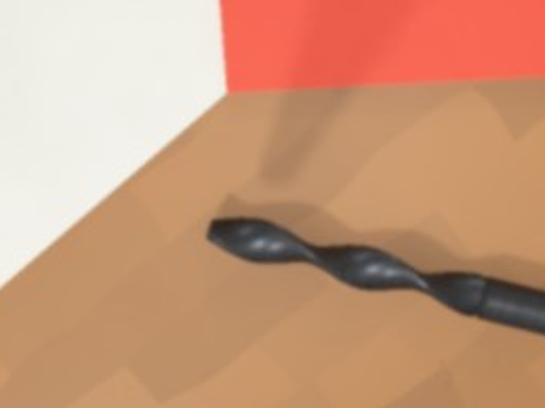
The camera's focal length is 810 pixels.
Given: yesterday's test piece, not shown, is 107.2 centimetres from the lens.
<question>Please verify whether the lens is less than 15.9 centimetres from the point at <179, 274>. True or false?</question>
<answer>False</answer>
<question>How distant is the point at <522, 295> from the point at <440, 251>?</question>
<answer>2.2 centimetres</answer>
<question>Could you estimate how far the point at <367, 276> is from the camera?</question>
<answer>18.6 centimetres</answer>
